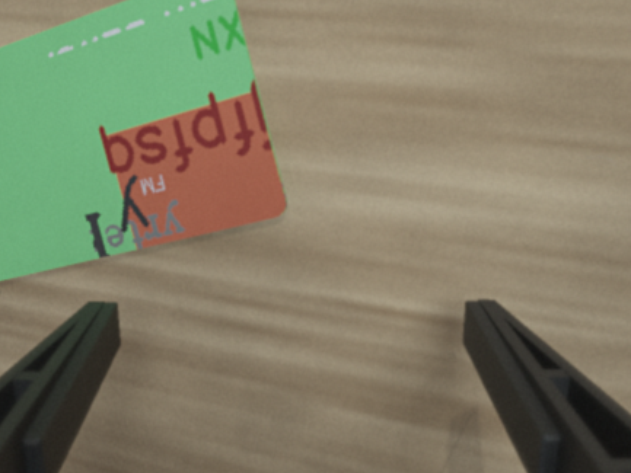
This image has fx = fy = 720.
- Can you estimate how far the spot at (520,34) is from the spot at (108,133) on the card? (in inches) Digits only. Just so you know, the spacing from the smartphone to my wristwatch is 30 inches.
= 3.6
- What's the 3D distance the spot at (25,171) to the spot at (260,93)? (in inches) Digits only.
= 2.5
